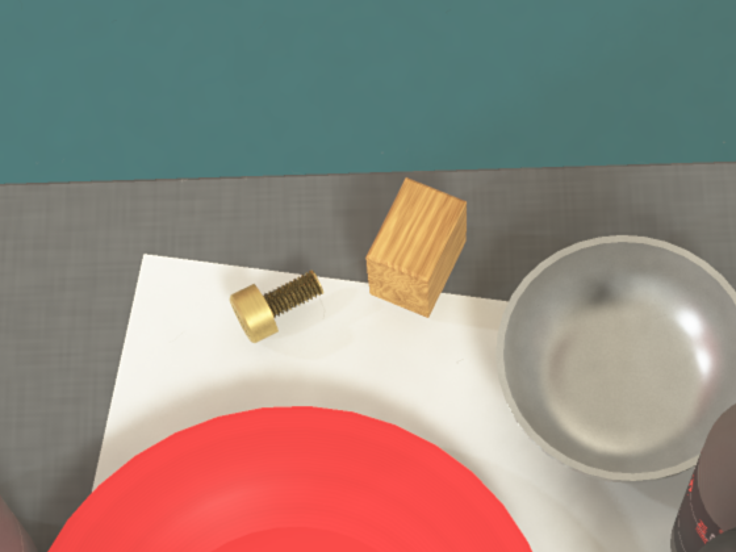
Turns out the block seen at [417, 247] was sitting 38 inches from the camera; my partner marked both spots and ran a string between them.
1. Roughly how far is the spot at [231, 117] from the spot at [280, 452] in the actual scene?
44.6 inches.
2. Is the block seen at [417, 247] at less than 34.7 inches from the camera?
No.
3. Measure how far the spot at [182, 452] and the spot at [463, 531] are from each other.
5.6 inches.
